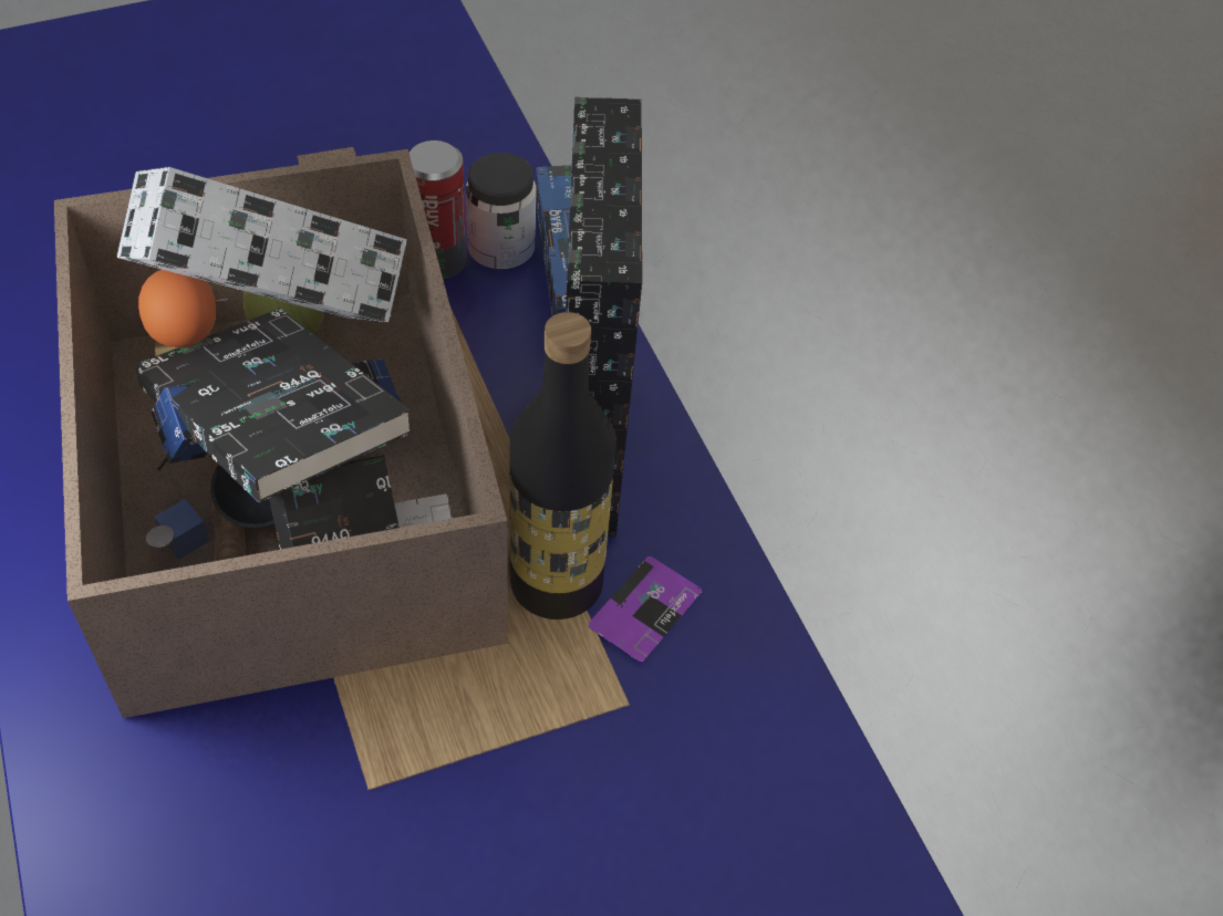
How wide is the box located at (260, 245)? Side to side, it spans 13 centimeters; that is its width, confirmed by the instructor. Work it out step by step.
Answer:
Actual size ≈ 13.0 cm, as given
Answer: 13.0 cm
